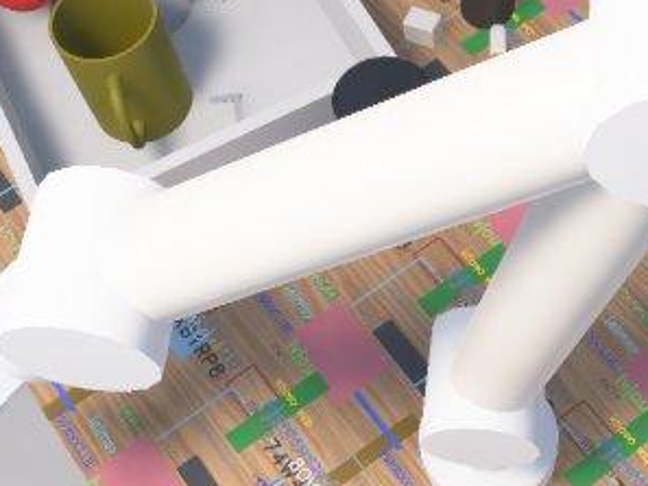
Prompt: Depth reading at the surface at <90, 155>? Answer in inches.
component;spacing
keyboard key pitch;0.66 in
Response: approximately 38.7 in

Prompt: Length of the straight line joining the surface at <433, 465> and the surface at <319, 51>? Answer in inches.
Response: approximately 15.7 in

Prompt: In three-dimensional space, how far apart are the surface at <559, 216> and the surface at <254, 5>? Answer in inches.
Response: approximately 24.2 in

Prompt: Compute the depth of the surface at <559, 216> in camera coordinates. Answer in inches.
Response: approximately 18.8 in

